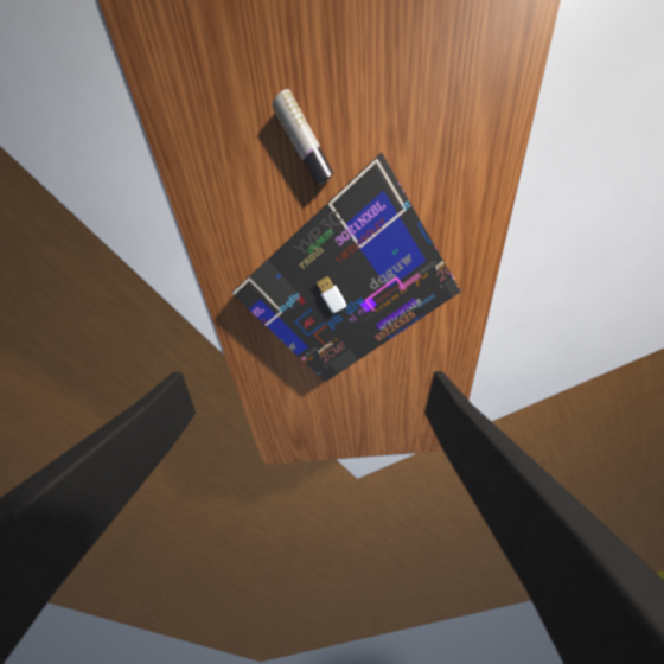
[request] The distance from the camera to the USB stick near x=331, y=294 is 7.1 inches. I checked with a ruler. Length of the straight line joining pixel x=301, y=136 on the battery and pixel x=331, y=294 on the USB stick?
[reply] 4.1 inches
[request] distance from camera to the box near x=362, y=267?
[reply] 7 inches
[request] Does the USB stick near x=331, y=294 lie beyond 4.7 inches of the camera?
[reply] Yes
